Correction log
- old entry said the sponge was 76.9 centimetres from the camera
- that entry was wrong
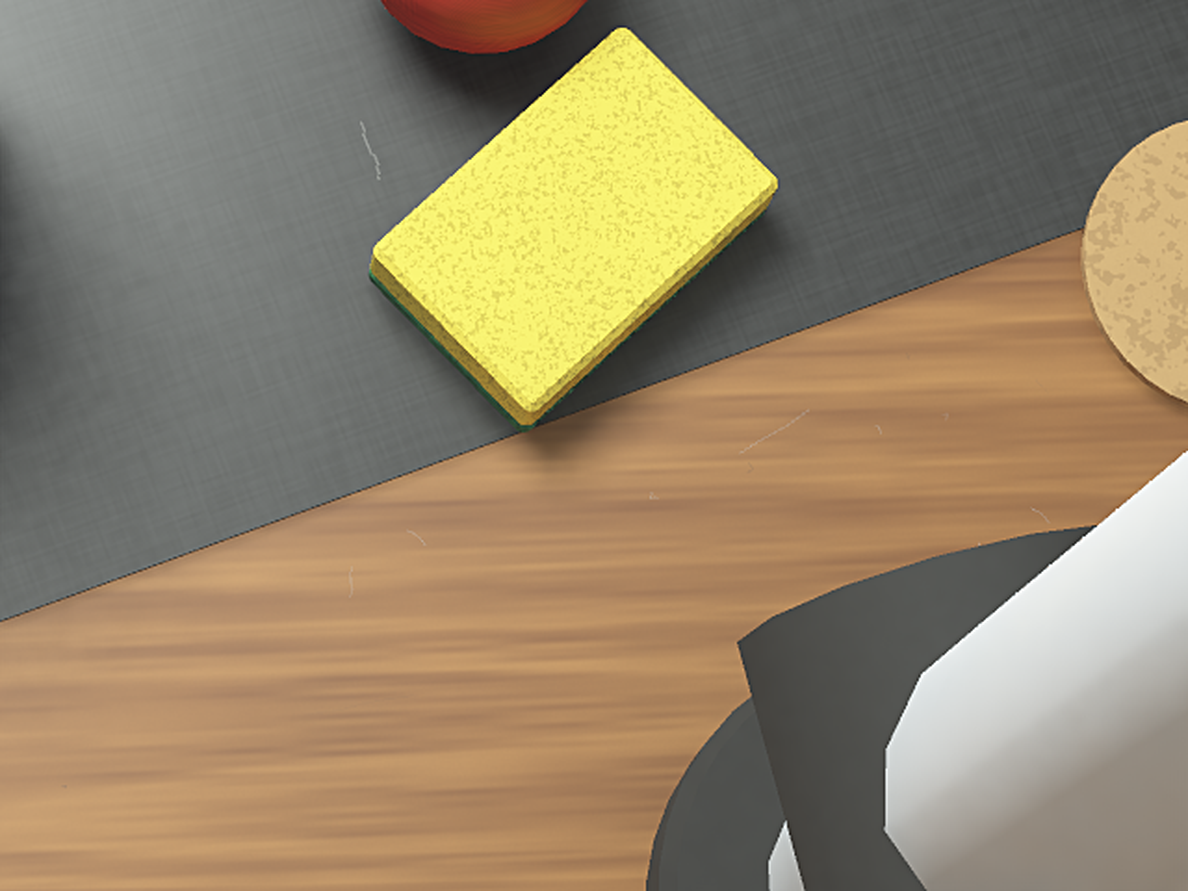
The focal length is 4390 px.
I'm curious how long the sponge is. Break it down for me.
Depth ~ 116.4 cm
Endpoints: (439, 350), (702, 107)
Size in the image = sqrt((702 - 439)**2 + (350 - 107)**2) = 358 px
Real size = depth * size in the image / focal length = 116.4 * 358 / 4390 = 9.5 cm
